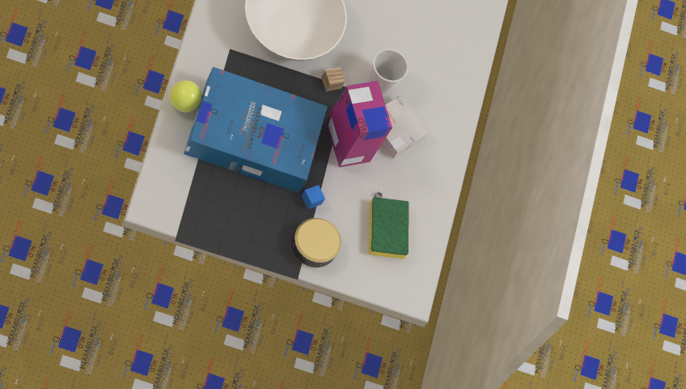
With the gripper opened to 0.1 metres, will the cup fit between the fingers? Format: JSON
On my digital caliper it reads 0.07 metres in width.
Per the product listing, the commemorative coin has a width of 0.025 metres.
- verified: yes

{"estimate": true}

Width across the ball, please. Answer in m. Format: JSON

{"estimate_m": 0.06}

